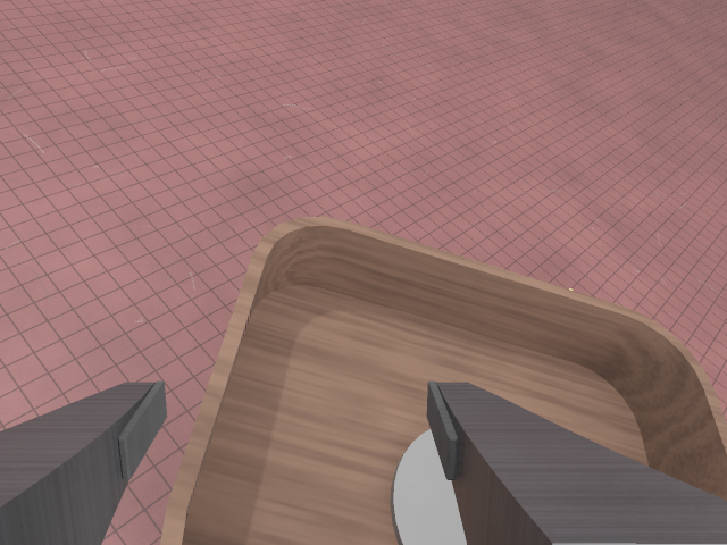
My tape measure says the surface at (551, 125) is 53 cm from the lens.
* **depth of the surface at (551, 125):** 53 cm
